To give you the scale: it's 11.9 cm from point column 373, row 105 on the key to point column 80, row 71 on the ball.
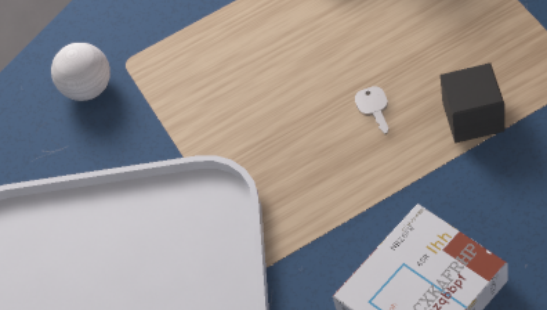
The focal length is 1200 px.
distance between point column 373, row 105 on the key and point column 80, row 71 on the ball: 11.9 cm
